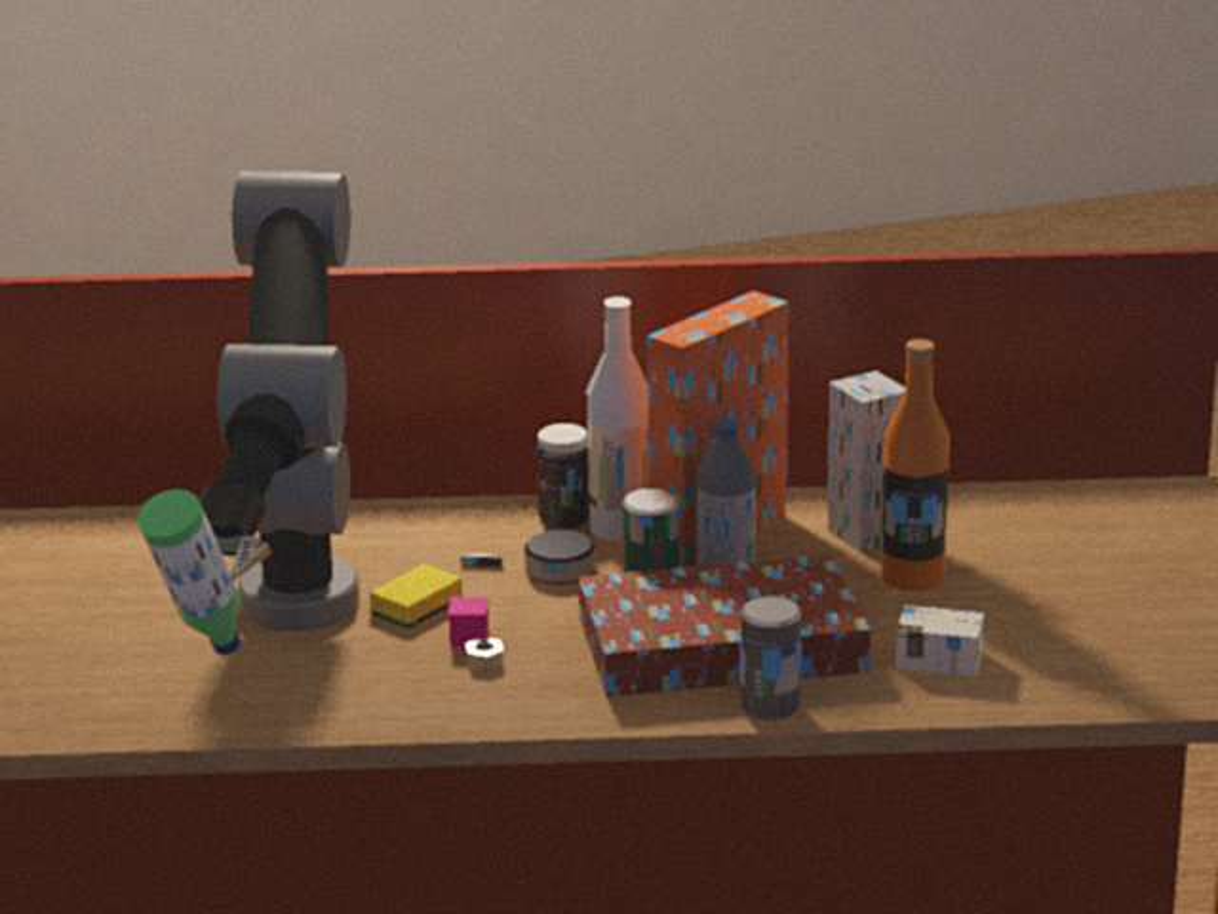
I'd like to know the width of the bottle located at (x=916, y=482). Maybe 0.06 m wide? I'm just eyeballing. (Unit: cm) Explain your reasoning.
Distance from the camera ≈ 337.6 cm
Endpoints: (883, 464), (948, 466)
Size in the image = √((948 - 883)² + (466 - 464)²) = 65 px
Focal length ≈ 2880 px
Real size = distance from the camera × size in the image / focal length = 337.6 × 65 / 2880 = 7.6 cm
